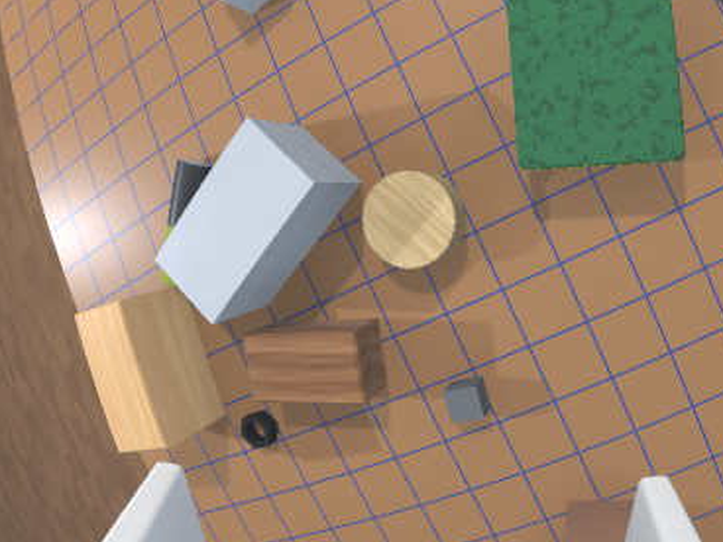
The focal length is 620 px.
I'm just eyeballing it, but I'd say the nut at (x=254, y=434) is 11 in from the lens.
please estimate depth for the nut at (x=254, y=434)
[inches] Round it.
roughly 14 in
